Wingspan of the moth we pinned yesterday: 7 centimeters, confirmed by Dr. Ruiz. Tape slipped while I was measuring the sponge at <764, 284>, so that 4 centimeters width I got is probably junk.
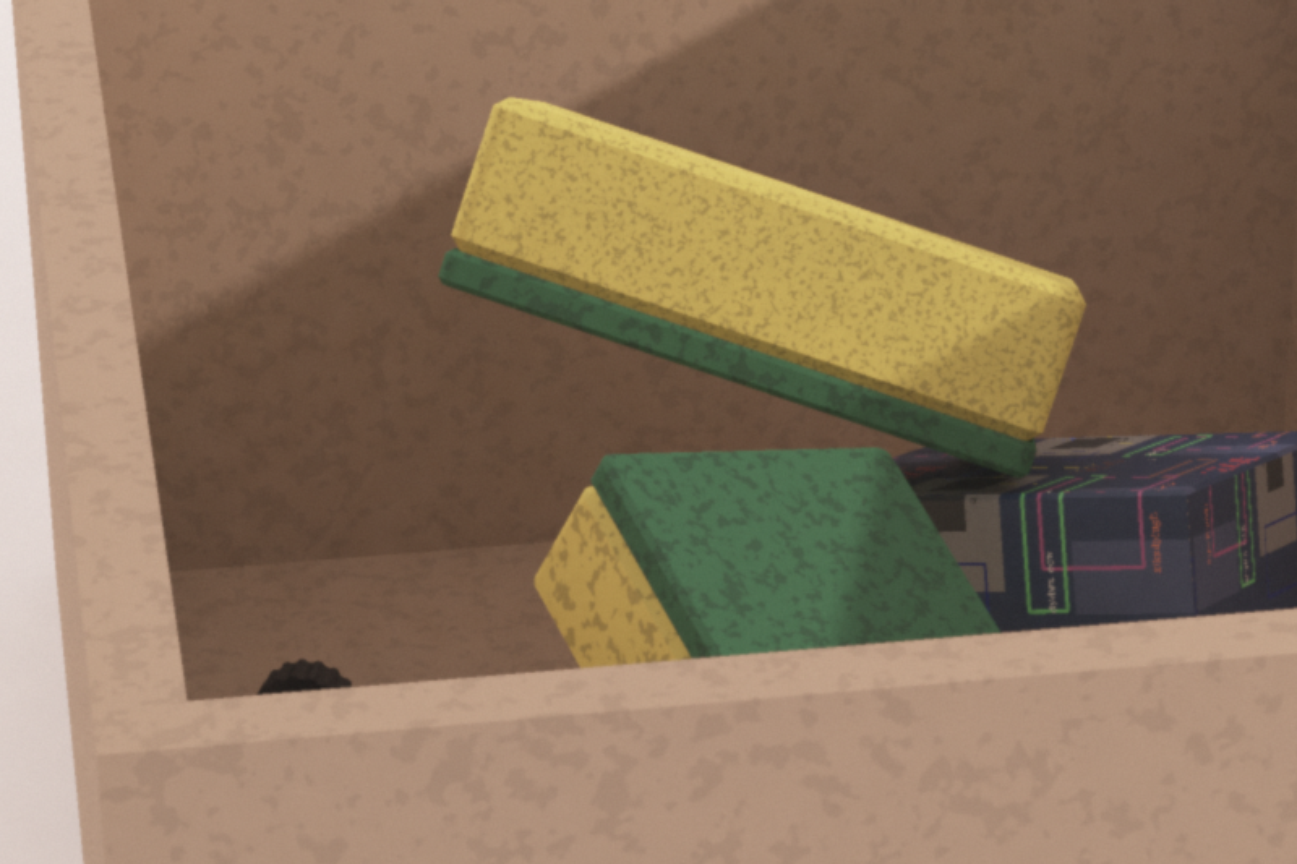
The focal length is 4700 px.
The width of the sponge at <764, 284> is 3 centimeters.
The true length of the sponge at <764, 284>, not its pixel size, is 10 centimeters.
